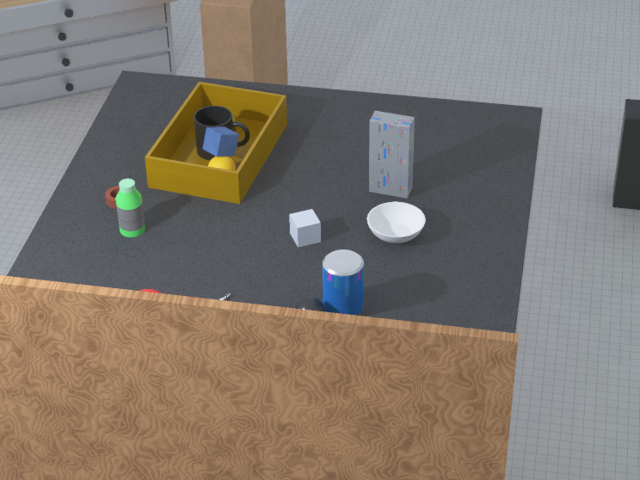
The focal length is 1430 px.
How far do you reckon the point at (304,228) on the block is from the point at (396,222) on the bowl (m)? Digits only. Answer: 0.19
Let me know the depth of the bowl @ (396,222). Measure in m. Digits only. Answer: 2.82
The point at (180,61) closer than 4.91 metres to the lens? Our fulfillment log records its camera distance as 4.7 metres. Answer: Yes.
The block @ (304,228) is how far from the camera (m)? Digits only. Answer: 2.59
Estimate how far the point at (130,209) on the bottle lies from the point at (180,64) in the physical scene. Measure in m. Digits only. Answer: 2.15
